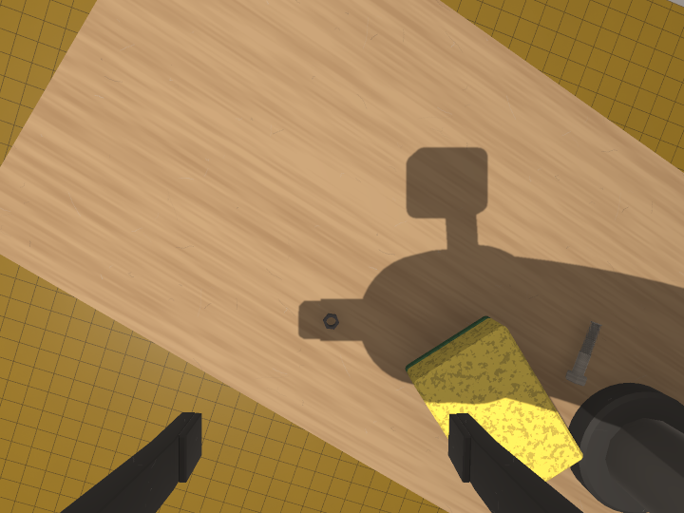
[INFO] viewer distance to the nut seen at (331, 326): 12.2 inches
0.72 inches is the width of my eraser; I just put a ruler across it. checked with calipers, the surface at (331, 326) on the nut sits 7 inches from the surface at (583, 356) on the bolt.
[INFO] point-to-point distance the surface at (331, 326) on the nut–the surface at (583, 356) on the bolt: 7 inches
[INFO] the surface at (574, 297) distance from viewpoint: 12.6 inches
